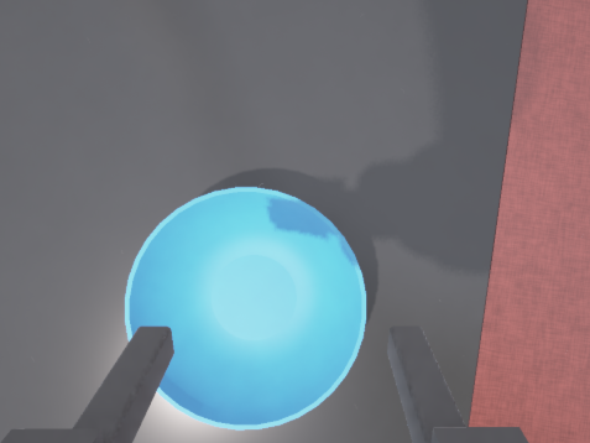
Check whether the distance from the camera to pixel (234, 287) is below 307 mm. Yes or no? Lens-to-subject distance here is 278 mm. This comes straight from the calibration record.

Yes.

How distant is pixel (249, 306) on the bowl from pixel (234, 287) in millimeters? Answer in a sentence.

It comes to 16 mm.

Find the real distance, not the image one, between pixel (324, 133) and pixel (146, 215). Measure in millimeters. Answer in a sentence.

I get 136 mm.

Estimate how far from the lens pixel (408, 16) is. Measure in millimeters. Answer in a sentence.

The camera is 284 mm from pixel (408, 16).

